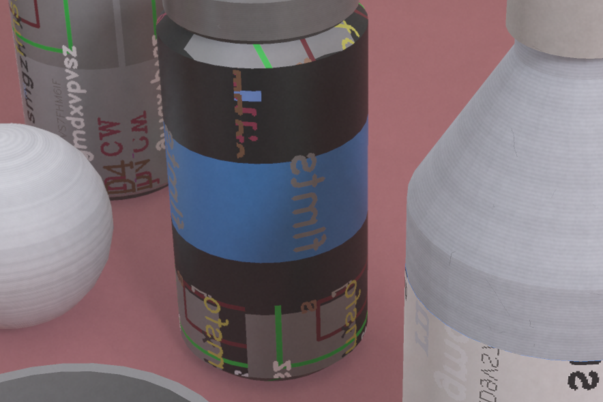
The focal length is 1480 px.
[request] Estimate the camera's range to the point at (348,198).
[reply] 43.5 centimetres
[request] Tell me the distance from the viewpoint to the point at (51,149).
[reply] 46.5 centimetres
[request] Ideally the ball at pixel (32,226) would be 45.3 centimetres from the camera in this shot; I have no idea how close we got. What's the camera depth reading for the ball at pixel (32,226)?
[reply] 45.1 centimetres
